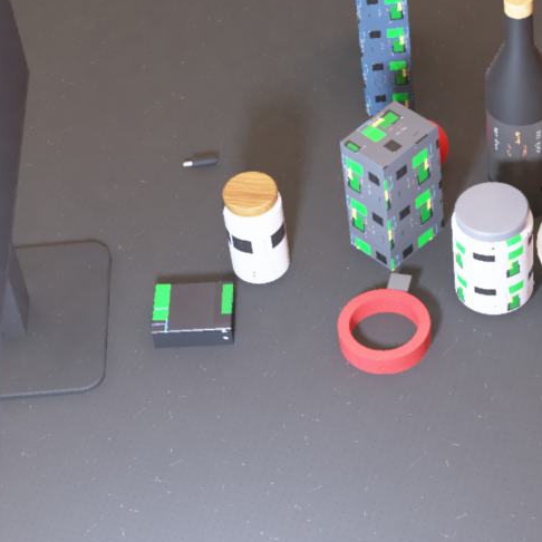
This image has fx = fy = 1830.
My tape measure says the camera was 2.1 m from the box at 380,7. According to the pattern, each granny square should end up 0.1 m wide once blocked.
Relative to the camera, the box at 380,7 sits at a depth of 2.1 m.
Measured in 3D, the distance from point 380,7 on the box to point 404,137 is 0.2 m.
